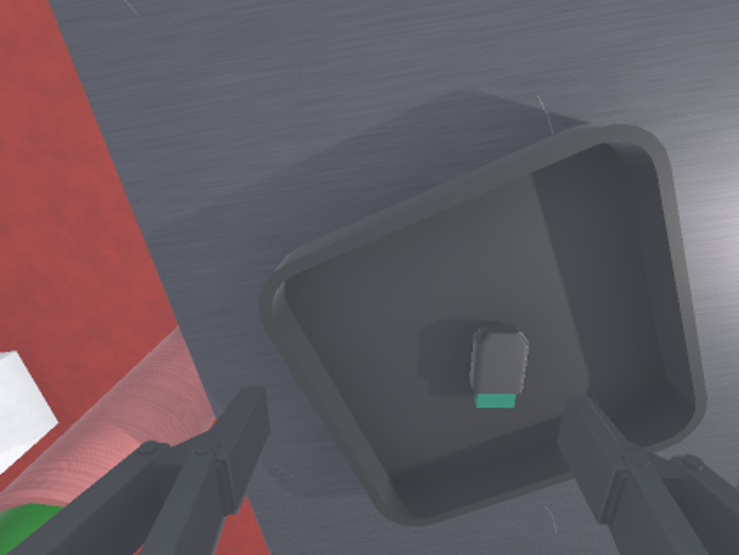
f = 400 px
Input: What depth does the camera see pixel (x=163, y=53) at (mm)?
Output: About 182 millimetres.
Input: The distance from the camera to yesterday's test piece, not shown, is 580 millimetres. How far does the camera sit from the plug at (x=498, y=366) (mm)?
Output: 206 millimetres from the camera.
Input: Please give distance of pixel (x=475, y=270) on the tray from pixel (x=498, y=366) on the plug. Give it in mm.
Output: They're about 52 millimetres apart.
